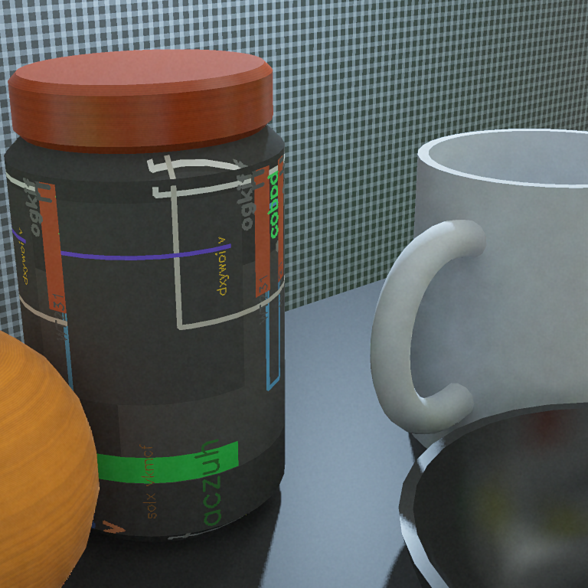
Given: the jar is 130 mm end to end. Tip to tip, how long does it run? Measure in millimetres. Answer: 130
